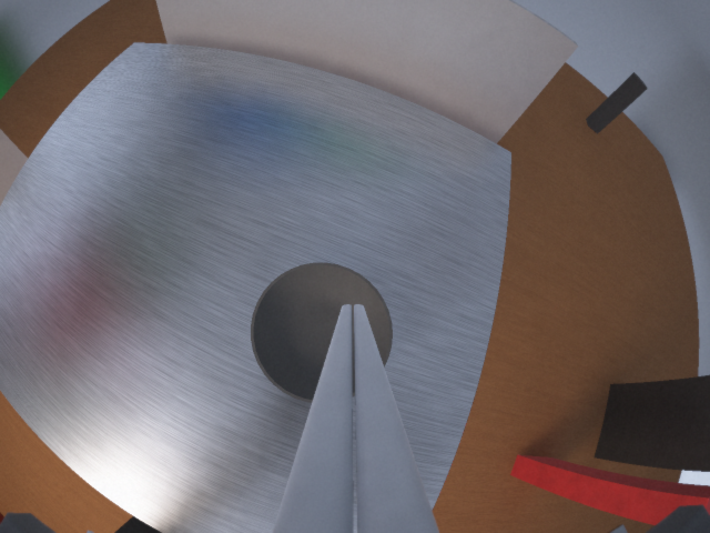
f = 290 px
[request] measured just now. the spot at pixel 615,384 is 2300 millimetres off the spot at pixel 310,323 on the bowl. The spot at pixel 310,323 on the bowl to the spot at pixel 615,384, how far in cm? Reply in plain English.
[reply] In the real scene, the spot at pixel 310,323 on the bowl and the spot at pixel 615,384 are separated by 230 cm, point to point.
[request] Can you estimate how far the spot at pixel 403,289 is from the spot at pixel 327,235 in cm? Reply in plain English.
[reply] A string stretched from the spot at pixel 327,235 to the spot at pixel 403,289 would measure 11.8 cm.
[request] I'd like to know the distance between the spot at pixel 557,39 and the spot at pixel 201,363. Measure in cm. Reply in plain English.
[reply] The distance from the spot at pixel 557,39 to the spot at pixel 201,363 is 75.7 cm.
